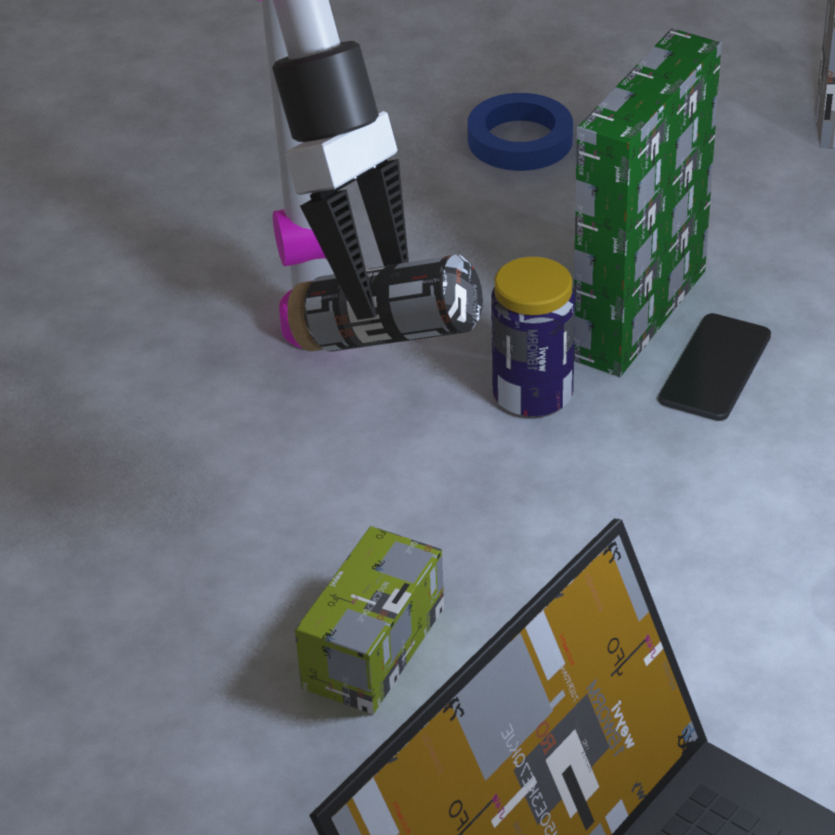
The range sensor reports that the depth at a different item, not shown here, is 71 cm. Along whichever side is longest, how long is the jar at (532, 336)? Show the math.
Distance from the camera ≈ 193.2 cm
Edges: (533, 256), (533, 416)
Span in the image = 416 − 256 = 160 px
Focal length ≈ 2120 px
Physical span = distance from the camera × span in the image / focal length = 193.2 × 160 / 2120 = 14.6 cm
